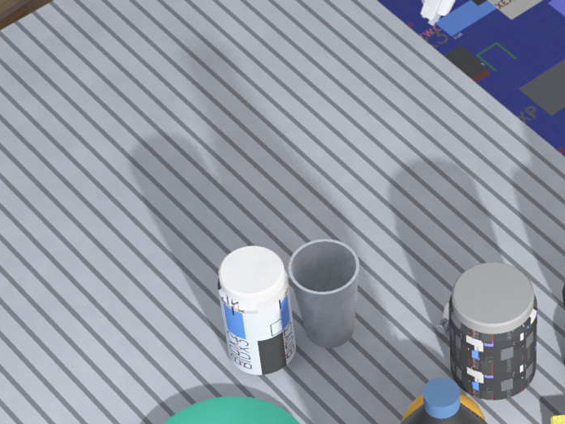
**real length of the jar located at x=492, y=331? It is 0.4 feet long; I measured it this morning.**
It's 0.4 feet long.

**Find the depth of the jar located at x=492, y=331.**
Depth: 6.1 feet.

